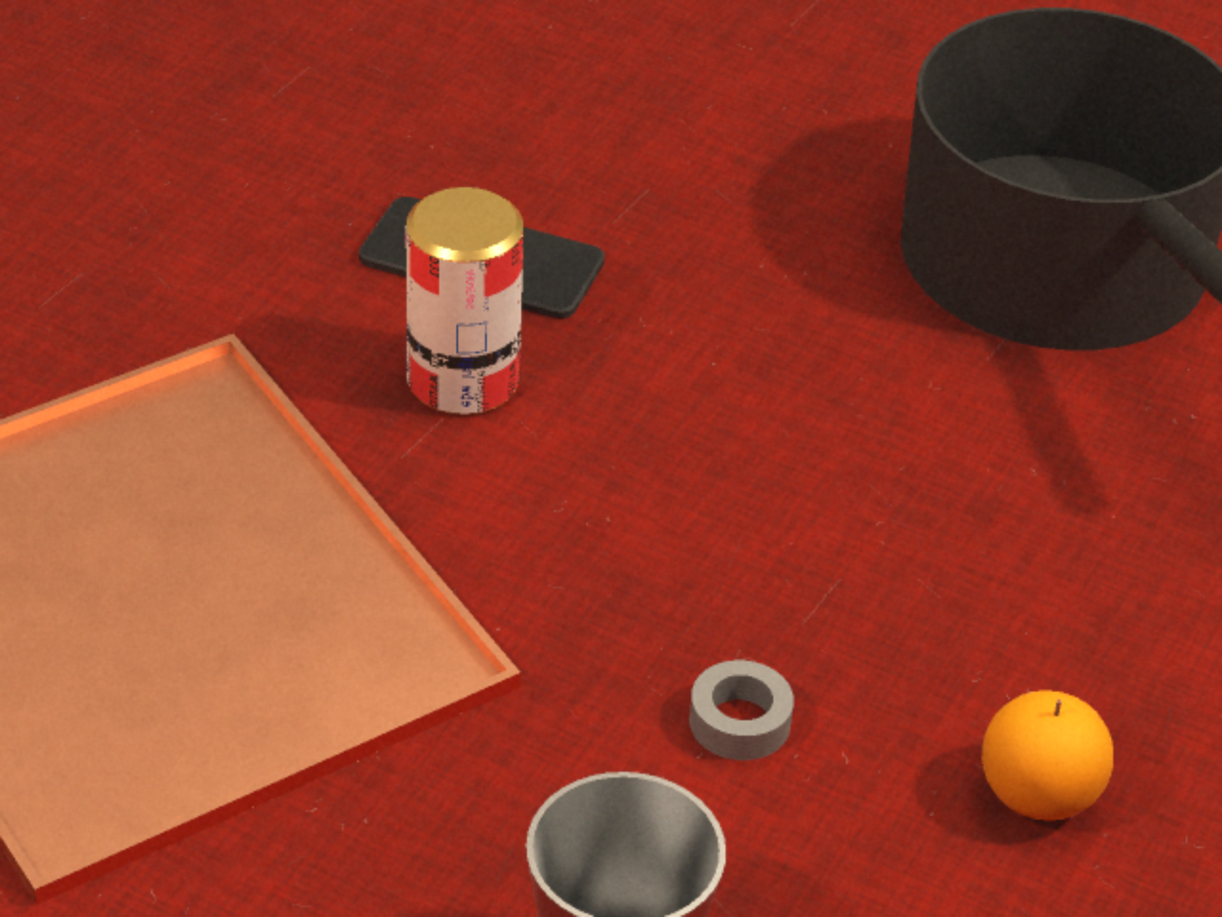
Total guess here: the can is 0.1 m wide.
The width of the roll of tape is 0.05 m.
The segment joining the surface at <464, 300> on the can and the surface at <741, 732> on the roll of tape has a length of 0.31 m.
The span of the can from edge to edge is 0.06 m.
